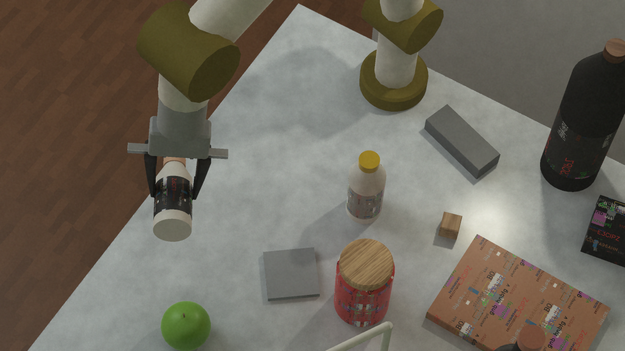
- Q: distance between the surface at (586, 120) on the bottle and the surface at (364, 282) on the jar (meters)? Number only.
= 0.38
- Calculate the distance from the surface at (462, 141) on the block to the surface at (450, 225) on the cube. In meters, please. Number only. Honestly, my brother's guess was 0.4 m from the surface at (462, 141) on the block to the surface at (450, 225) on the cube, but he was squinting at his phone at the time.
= 0.15
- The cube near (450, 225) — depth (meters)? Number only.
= 1.76
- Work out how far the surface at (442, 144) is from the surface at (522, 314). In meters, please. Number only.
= 0.3
